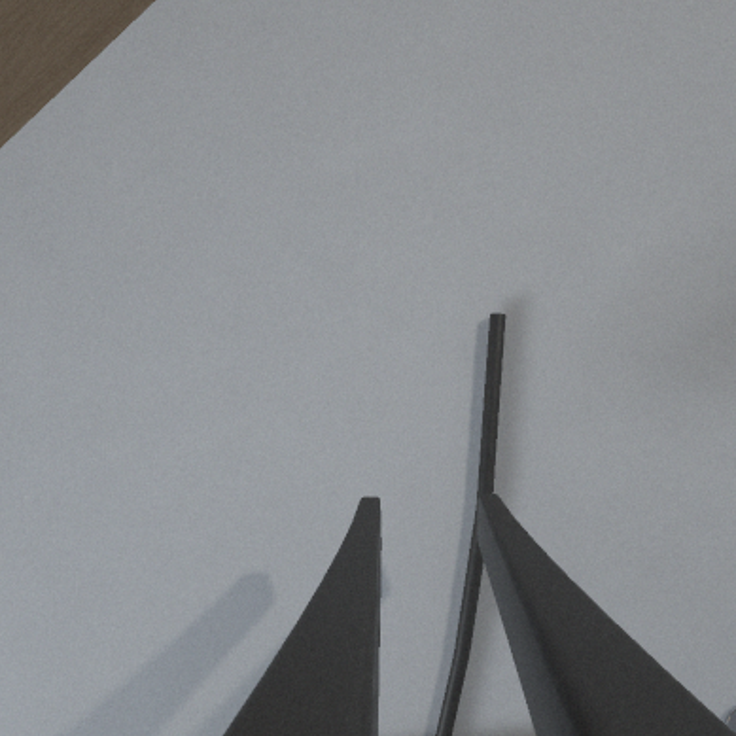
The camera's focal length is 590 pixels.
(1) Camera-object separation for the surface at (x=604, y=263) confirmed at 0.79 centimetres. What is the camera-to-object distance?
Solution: 0.79 centimetres can't be right. It looks like about 19.7 centimetres.
